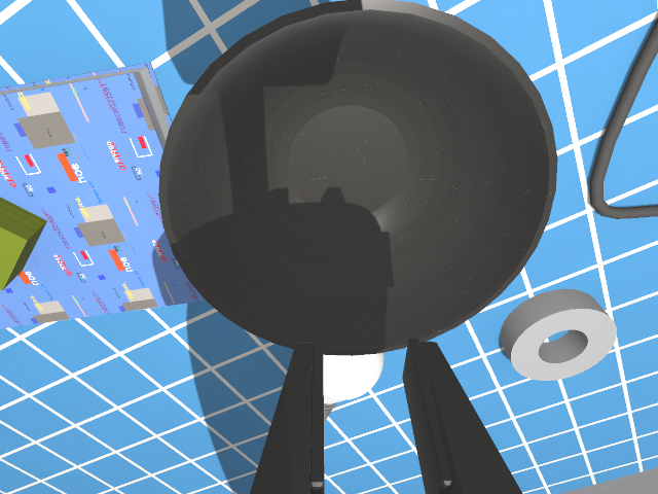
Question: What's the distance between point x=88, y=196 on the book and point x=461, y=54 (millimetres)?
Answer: 176 mm

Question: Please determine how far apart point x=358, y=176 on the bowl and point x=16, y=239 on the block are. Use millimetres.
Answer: About 164 mm apart.

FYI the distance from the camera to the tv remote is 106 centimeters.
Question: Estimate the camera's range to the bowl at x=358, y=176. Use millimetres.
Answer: 219 mm.

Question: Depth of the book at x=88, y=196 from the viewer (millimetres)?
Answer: Close to 199 mm.

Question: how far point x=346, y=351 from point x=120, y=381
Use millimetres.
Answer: Straight line: 196 mm.

